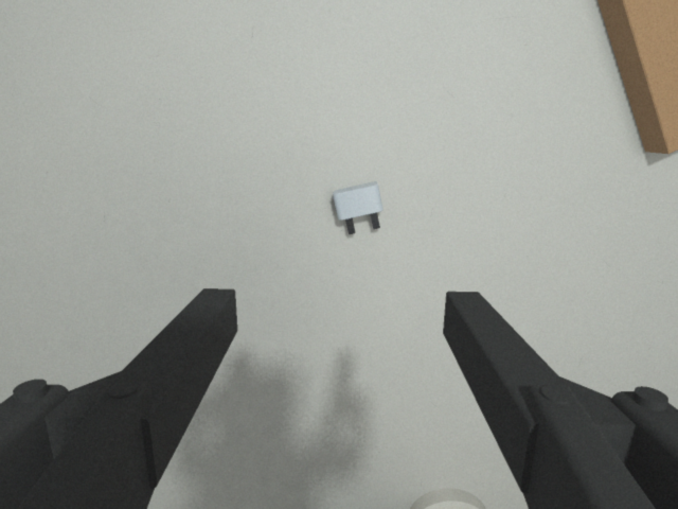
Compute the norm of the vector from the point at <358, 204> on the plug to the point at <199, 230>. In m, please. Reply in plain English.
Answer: As the crow flies, the point at <358, 204> on the plug to the point at <199, 230> is 0.15 metres.
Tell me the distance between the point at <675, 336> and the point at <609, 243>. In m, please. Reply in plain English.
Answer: The direct distance between the point at <675, 336> and the point at <609, 243> works out to 0.12 metres.
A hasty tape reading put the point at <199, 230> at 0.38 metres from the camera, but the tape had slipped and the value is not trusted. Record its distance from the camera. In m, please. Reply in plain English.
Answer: The depth of the point at <199, 230> is 0.4 metres.
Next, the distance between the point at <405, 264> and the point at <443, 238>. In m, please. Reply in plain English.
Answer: The distance from the point at <405, 264> to the point at <443, 238> is 0.04 metres.
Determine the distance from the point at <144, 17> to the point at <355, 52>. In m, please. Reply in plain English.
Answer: From the point at <144, 17> to the point at <355, 52> it is 0.17 metres.
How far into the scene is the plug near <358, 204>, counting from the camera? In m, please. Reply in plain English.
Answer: Along the camera's viewing axis, the plug near <358, 204> is 0.36 metres out.
